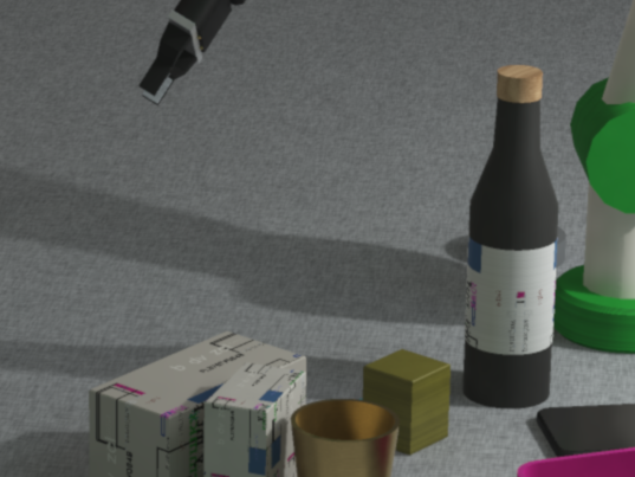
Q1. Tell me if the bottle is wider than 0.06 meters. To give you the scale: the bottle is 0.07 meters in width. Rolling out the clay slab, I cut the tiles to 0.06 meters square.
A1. yep

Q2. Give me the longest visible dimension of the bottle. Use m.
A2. 0.28 meters

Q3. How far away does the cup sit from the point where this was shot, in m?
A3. 2.2 meters

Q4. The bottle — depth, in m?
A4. 2.45 meters

